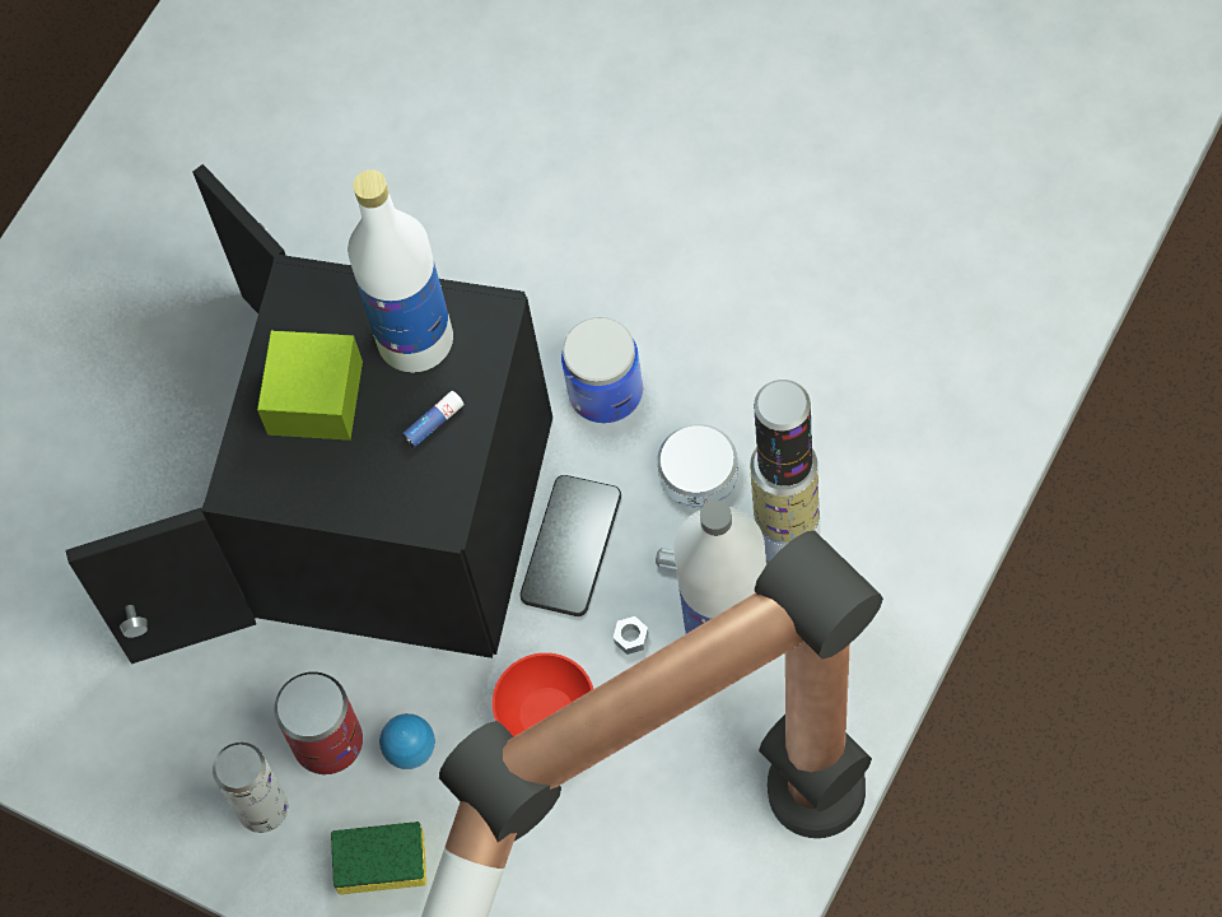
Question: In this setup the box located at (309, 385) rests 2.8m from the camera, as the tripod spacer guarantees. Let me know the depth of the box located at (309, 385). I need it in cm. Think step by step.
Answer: Distance from the camera = 280.0 cm (as stated)
Answer: 280.0 cm
